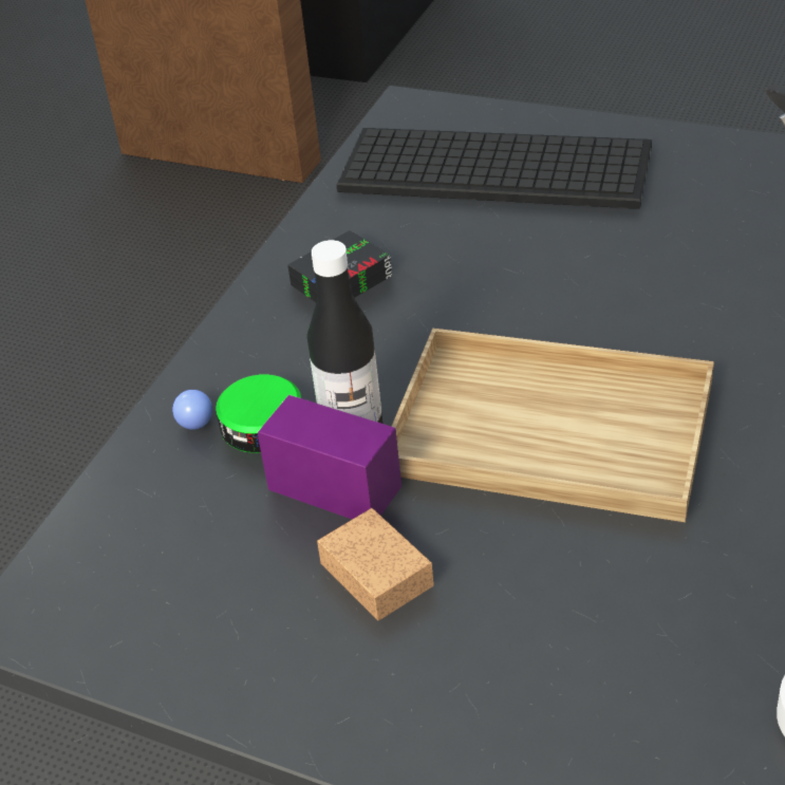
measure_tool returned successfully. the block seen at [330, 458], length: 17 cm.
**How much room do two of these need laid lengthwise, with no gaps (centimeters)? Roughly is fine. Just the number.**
34

